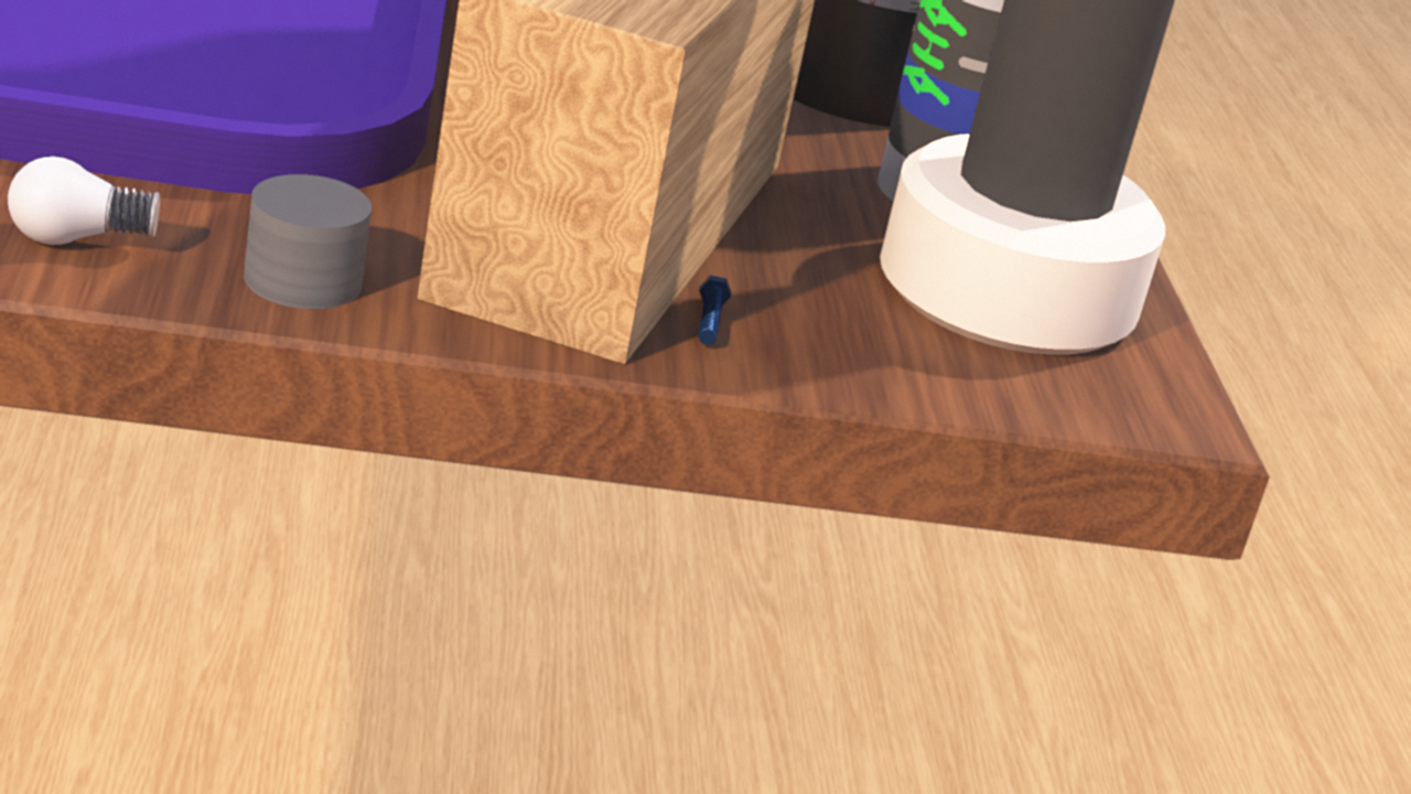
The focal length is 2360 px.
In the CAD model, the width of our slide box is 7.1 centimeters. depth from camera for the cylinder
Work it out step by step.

Physical size ≈ 2.9 cm
Opposite edges: (248, 235), (365, 248)
Size in the image = √((365 - 248)² + (248 - 235)²) = 118 px
Depth = focal length · physical size / size in the image = 2360 · 2.9 / 118 = 58.0 cm
